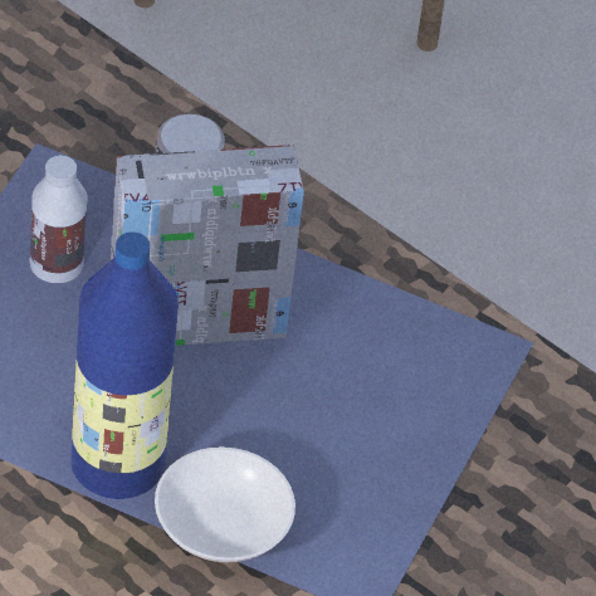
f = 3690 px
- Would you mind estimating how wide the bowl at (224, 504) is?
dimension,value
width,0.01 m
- 0.01 m can't be right. It looks like about 0.13 m.
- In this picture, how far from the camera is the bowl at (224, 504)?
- 3.41 m
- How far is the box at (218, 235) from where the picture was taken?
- 3.43 m
